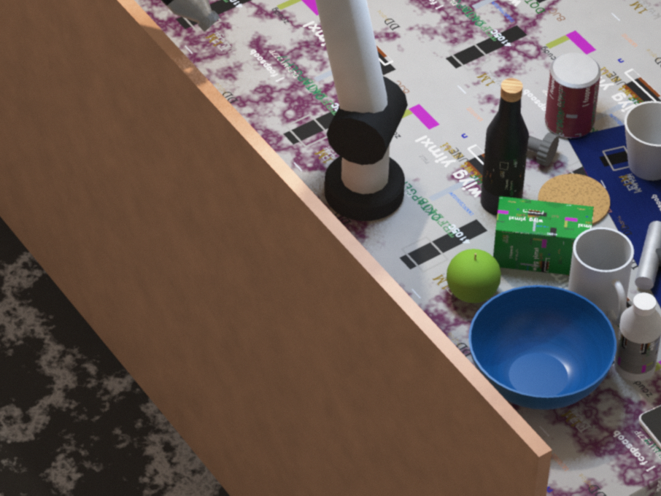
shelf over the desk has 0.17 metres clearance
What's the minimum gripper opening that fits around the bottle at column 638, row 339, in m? Edge to edge, the bottle at column 638, row 339 spans 0.06 metres.
